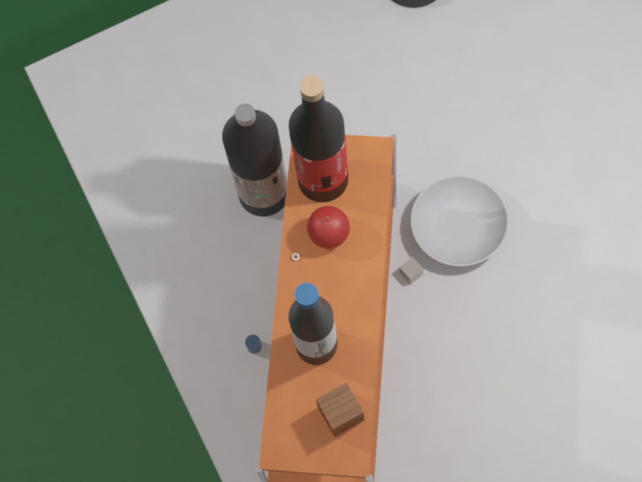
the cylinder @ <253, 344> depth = 2.15 m
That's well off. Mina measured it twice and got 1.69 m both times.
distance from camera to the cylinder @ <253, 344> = 1.69 m
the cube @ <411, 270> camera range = 1.71 m
